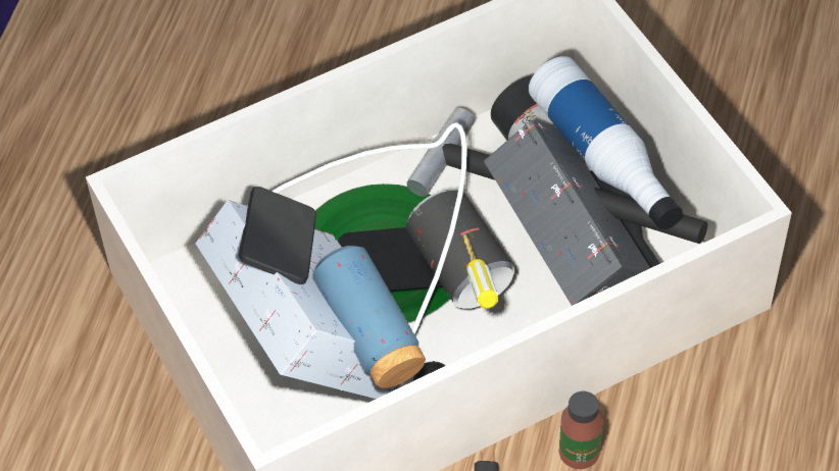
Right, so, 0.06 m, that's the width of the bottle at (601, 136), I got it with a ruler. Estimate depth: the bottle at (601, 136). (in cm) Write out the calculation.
True size = 6.0 cm (your figure)
Edge pixels: (586, 163), (630, 126)
Size in the image = sqrt((630 - 586)**2 + (163 - 126)**2) = 57 px
Focal length ~ 1990 px
Distance = focal length * true size / size in the image = 1990 * 6.0 / 57 = 209.5 cm
